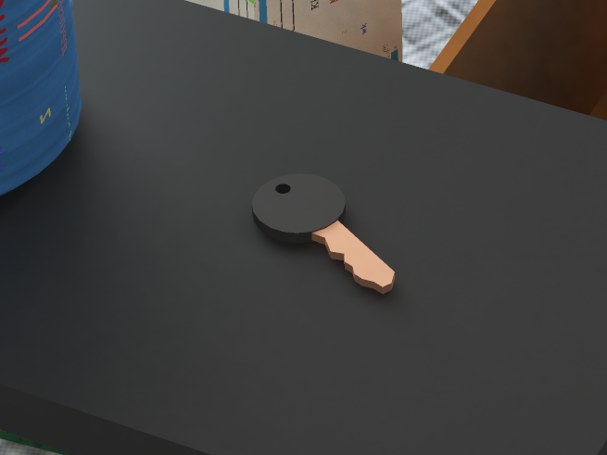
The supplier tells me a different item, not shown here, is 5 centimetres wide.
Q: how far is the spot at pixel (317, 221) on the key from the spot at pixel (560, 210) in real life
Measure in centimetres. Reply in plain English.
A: 6 centimetres or so.
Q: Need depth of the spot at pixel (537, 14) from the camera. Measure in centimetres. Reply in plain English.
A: Maybe 131 centimetres.
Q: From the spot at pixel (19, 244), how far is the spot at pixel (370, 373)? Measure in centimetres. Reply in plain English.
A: approx 10 centimetres
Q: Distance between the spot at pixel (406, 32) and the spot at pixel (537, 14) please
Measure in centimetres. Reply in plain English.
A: That's roughly 15 centimetres.
